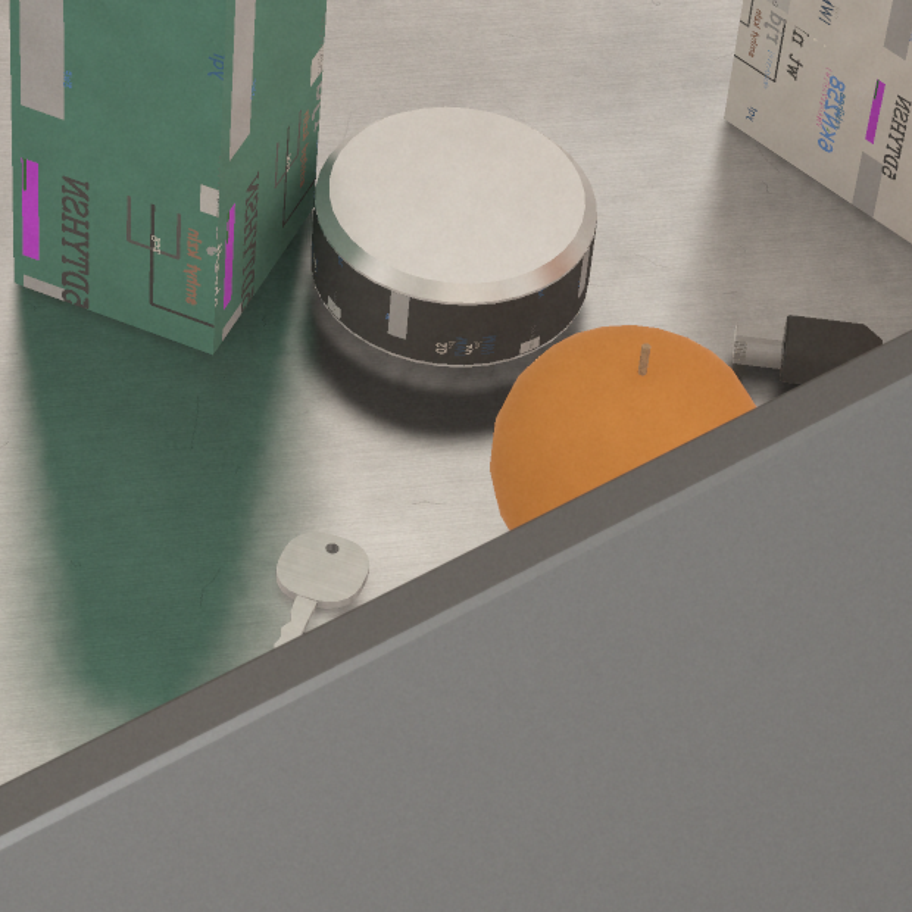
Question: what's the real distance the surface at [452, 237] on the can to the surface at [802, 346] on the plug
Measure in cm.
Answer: Approximately 11cm.

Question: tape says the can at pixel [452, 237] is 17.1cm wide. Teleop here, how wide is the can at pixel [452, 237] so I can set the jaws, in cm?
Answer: 17.1cm.

